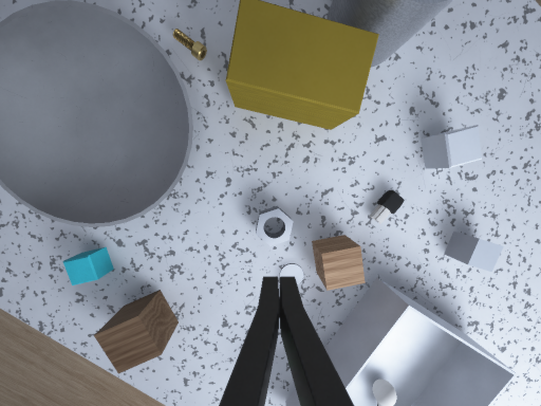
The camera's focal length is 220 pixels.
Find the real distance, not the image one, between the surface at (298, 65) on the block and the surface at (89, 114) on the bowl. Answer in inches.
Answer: 7.3
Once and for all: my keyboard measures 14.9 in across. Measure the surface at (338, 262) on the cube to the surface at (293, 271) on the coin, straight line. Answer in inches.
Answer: 2.1
